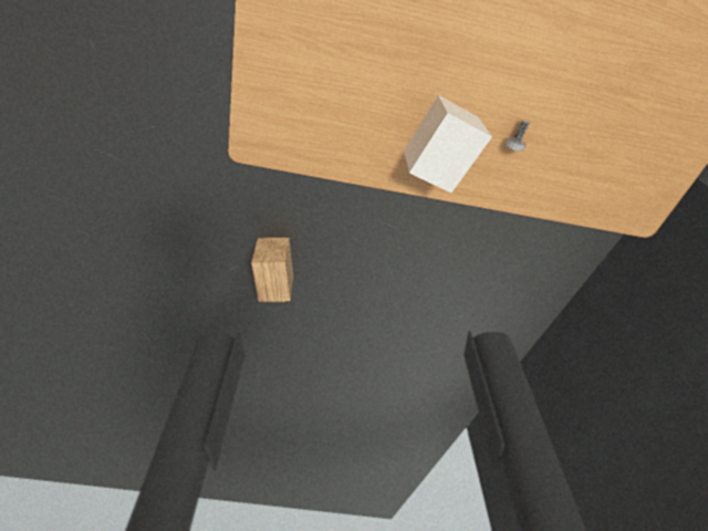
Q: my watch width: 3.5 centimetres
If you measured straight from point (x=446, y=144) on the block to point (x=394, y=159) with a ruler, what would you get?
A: 7.3 centimetres
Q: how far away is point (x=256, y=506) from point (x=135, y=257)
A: 233.2 centimetres
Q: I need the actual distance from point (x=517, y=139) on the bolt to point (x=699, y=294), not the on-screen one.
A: 47.7 centimetres
